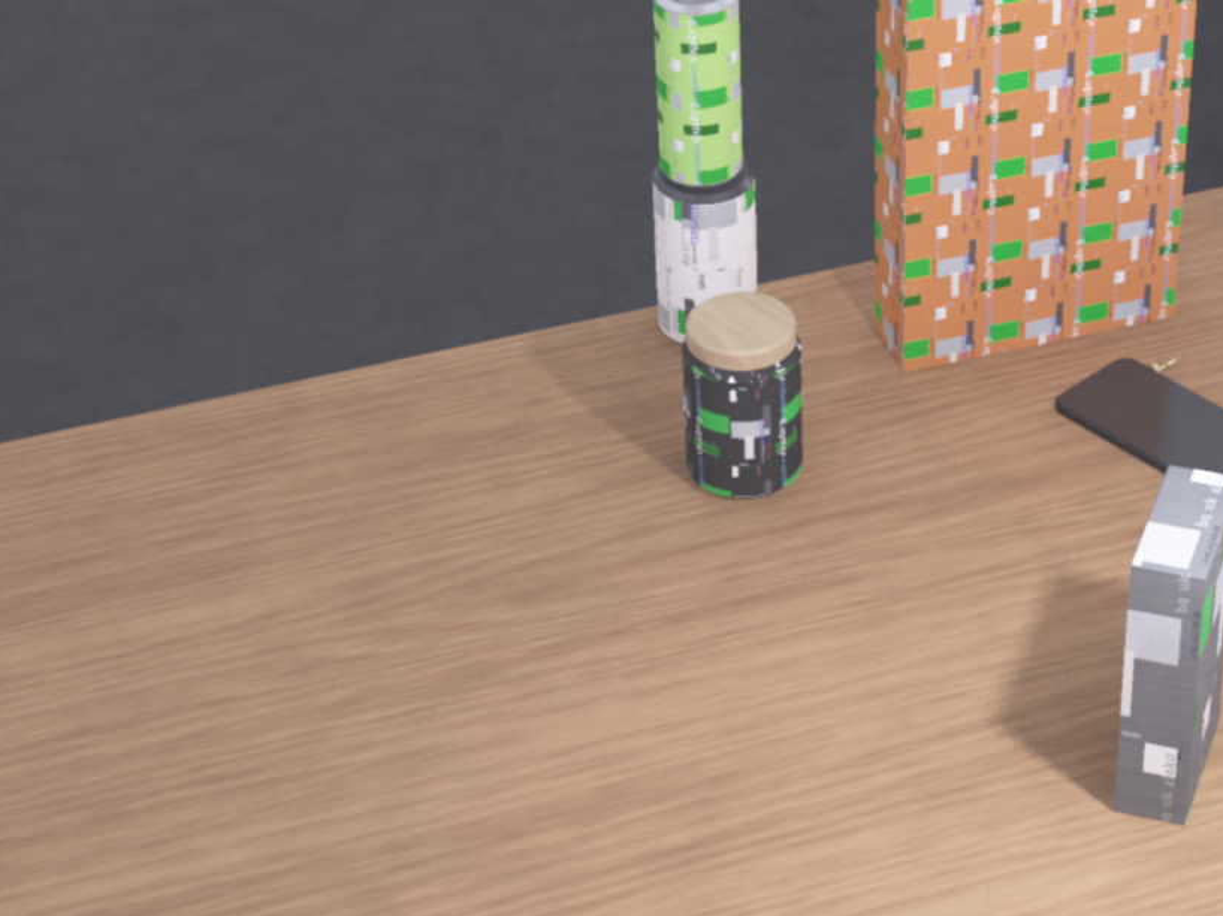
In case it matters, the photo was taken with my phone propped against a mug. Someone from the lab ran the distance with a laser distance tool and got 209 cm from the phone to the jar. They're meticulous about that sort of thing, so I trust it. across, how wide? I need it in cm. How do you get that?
Depth ≈ 209.0 cm (given)
Opposite edges: (684, 396), (801, 394)
Span in the image = √((801 − 684)² + (396 − 394)²) = 117 px
Focal length ≈ 3390 px
True span = depth × span in the image / focal length = 209.0 × 117 / 3390 = 7.2 cm
